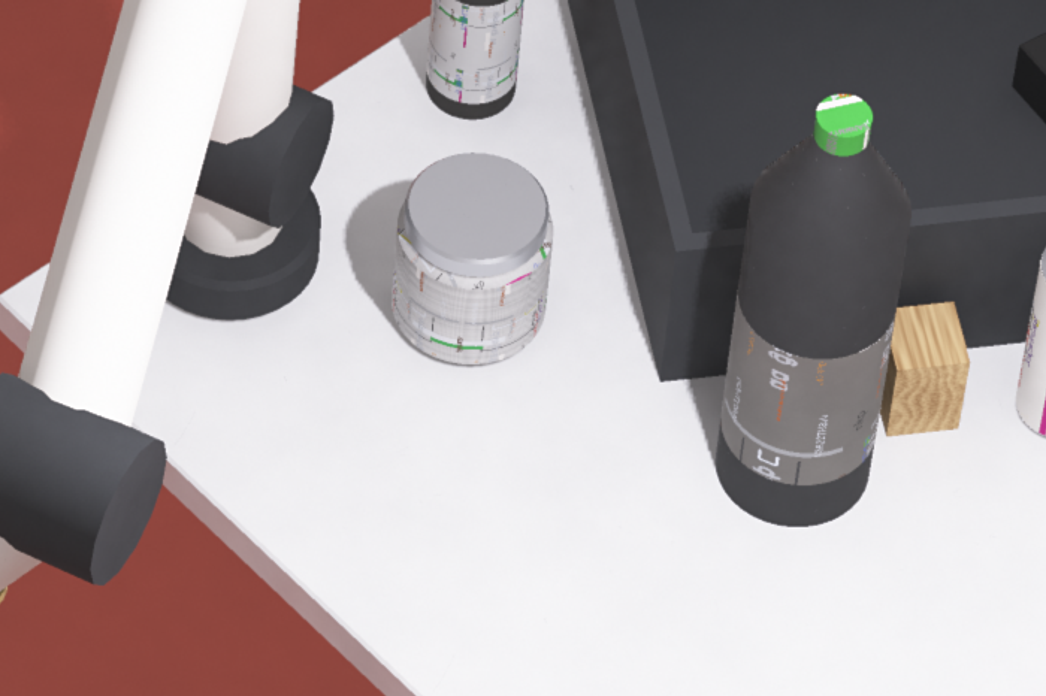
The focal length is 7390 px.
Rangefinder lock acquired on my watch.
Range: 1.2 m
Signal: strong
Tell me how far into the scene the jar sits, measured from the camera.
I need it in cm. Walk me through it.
Physical size ≈ 8.7 cm
Endpoints: (395, 252), (548, 264)
Size in pixels = √((548 − 395)² + (264 − 252)²) = 153 px
Depth = focal length × physical size ÷ size in pixels = 7390 × 8.7 ÷ 153 = 420.2 cm
